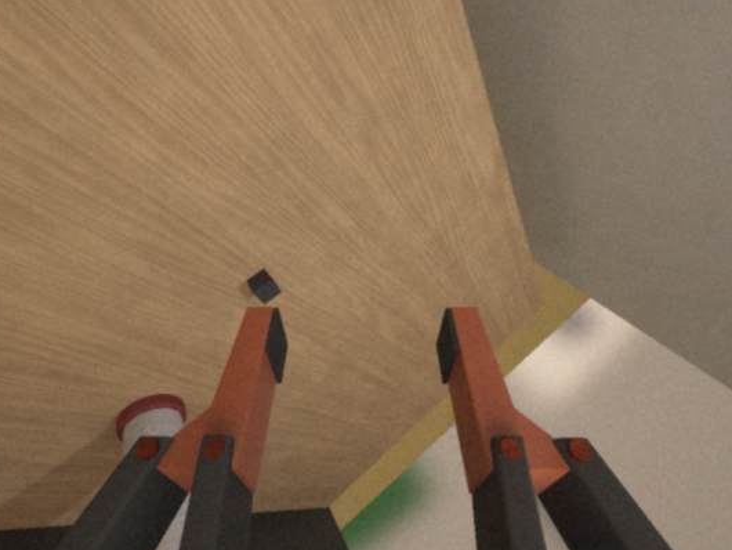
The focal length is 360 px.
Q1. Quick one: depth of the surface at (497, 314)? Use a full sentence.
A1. The distance from the camera to the surface at (497, 314) is 97.3 centimetres.

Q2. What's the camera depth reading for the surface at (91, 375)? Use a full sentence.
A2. Relative to the camera, the surface at (91, 375) sits at a depth of 43.9 centimetres.

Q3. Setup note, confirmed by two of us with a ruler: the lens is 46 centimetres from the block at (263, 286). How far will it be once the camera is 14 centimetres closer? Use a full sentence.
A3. That would be 32 centimetres.

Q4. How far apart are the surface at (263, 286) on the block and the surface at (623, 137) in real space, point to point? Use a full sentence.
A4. Going straight from the surface at (263, 286) on the block to the surface at (623, 137) covers 54.4 centimetres.

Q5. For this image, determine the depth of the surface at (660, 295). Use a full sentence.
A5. The camera is separated from the surface at (660, 295) by 75.8 centimetres.

